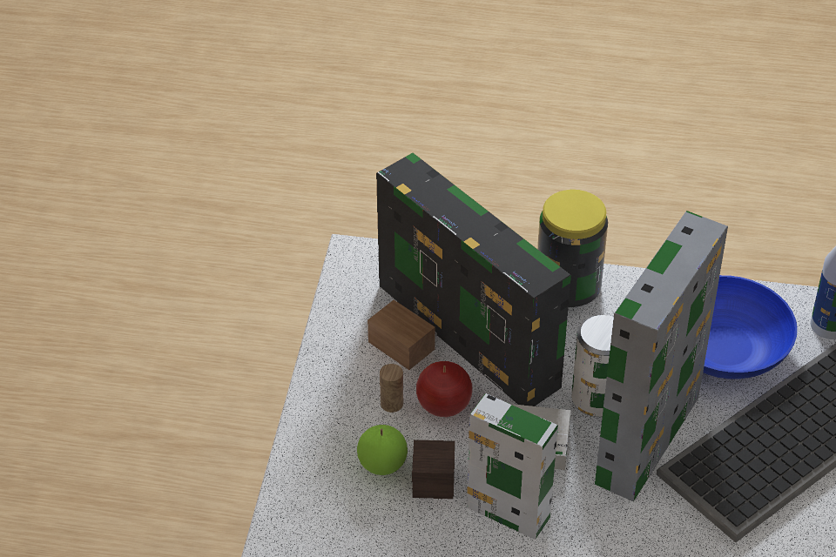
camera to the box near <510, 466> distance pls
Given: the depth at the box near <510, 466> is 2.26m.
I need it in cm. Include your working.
Depth: about 226.0 cm (as stated)
So the depth is 226.0 cm.
